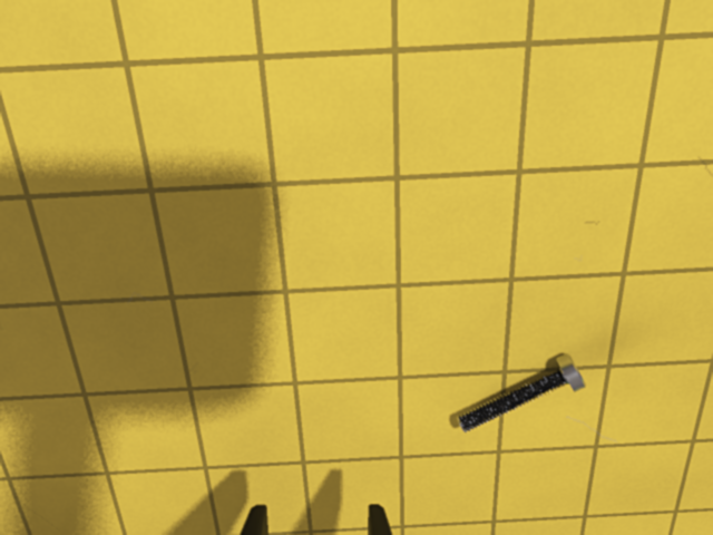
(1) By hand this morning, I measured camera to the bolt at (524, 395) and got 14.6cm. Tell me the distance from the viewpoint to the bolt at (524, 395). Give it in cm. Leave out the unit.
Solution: 14.6
